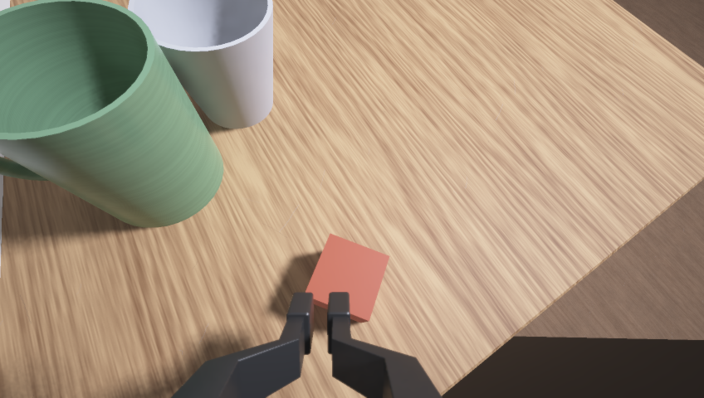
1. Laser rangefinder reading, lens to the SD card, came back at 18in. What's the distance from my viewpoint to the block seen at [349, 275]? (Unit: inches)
6.5
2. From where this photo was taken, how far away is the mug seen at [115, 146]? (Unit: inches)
5.2
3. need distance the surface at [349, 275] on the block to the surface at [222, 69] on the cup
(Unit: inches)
5.7
